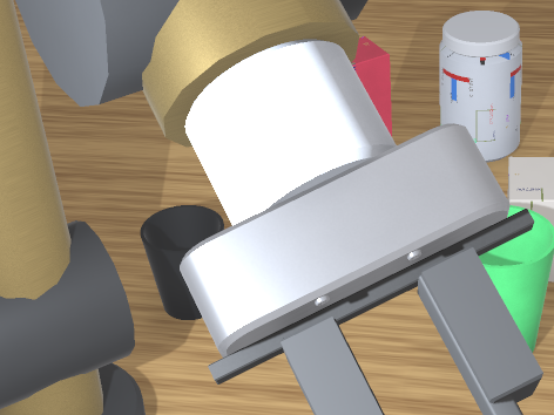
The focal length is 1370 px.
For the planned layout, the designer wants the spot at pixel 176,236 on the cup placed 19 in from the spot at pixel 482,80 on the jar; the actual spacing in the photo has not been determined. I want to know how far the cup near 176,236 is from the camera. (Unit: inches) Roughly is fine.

about 45 in

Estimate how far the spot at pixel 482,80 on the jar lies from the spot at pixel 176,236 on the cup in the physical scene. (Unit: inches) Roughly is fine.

about 13 in

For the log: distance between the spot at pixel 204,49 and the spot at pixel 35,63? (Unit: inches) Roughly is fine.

about 43 in

